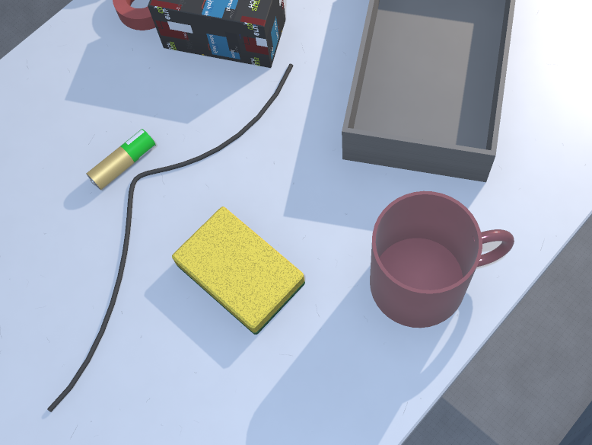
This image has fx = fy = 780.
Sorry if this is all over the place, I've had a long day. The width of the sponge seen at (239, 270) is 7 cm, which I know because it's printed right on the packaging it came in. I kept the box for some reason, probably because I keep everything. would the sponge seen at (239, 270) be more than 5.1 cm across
yes

